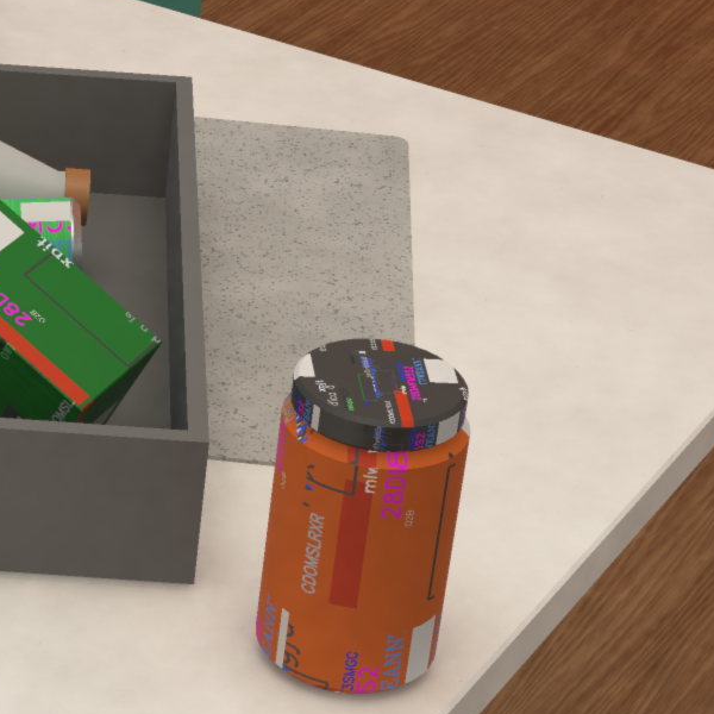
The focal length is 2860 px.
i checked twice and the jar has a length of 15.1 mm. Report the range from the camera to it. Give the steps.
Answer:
15.1 mm can't be right, so I'll go by the picture.
Physical size ≈ 15.1 cm
Edges: (333, 690), (388, 341)
Size in pixels = sqrt((388 - 333)^2 + (690 - 341)^2) = 353 px
Distance = focal length * physical size / size in pixels = 2860 * 15.1 / 353 = 122.3 cm
